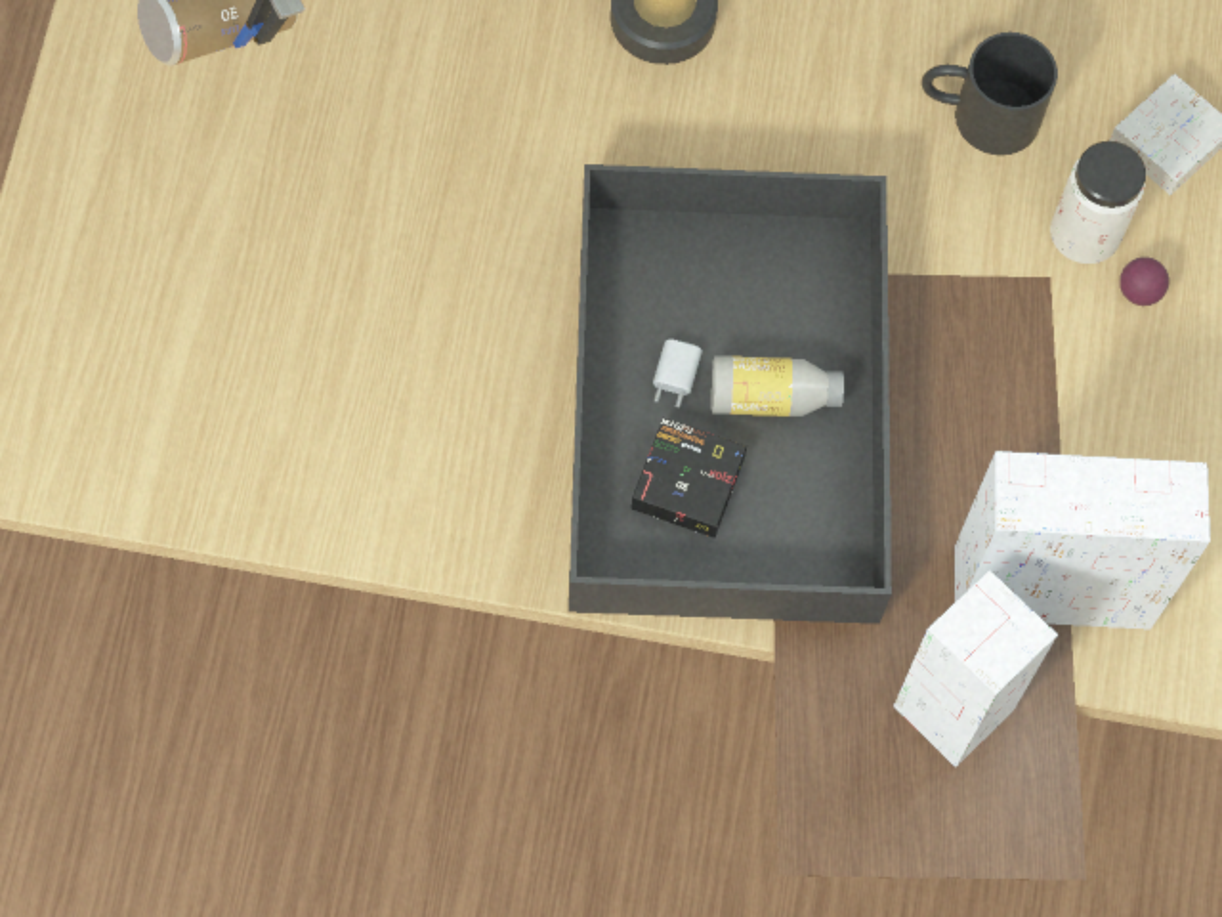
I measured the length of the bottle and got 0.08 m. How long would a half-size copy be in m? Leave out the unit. 0.04
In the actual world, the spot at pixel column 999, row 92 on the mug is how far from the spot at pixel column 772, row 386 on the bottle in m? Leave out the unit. 0.28
